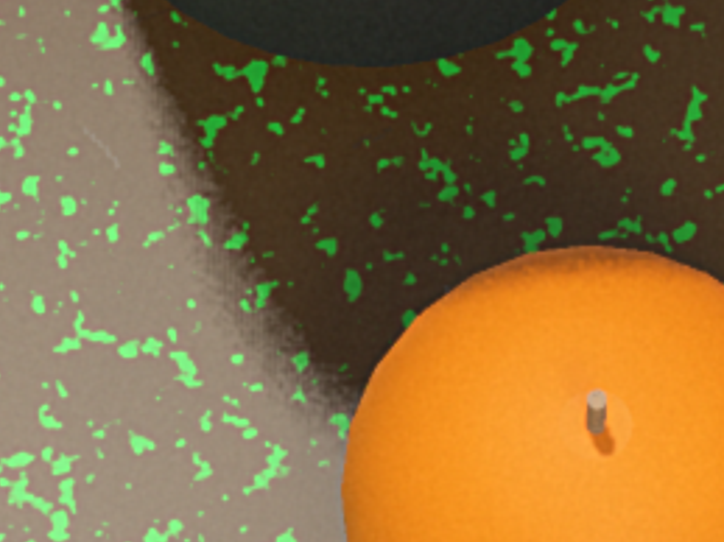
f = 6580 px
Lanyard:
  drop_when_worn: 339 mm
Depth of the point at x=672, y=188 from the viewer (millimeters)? Around 896 millimeters.
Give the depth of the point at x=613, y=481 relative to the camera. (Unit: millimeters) Around 821 millimeters.
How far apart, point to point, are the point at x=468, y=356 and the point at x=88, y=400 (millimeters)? Around 76 millimeters.
